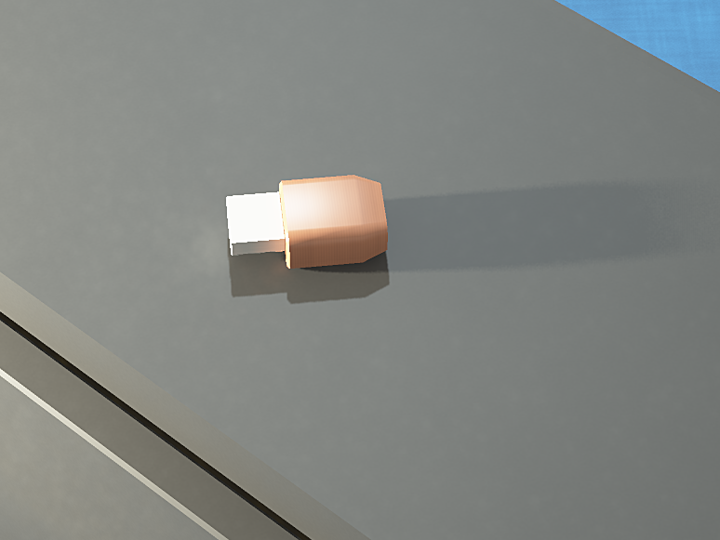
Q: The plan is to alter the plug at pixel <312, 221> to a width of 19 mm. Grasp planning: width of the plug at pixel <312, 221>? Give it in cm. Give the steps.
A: Depth ≈ 50.9 cm
Endpoints: (303, 179), (311, 266)
Apparent size = √((311 - 303)² + (266 - 179)²) = 87 px
Focal length ≈ 2200 px
Physical size = depth · apparent size / focal length = 50.9 · 87 / 2200 = 2.0 cm
